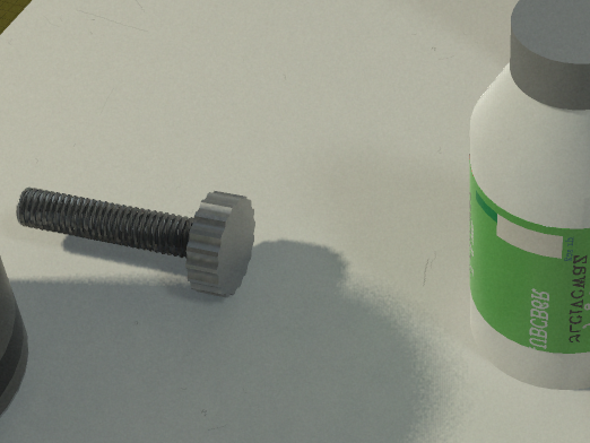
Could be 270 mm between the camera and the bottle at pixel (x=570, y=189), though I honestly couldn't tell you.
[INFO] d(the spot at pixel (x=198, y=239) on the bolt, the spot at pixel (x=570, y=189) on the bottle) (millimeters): 110
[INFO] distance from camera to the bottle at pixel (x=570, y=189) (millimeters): 323
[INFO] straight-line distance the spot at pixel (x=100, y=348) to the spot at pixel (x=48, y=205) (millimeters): 46
